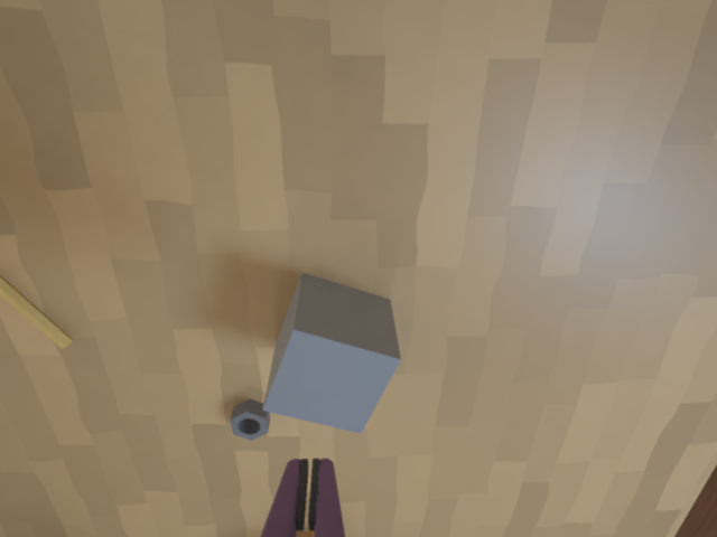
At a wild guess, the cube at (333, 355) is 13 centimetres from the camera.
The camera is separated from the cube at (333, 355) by 15.3 centimetres.
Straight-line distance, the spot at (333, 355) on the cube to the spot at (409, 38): 10.4 centimetres.
